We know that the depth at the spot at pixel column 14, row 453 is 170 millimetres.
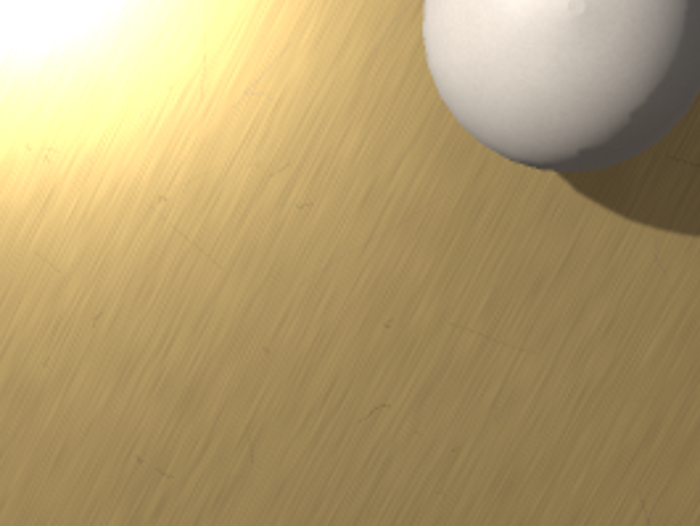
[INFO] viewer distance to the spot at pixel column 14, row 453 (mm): 170
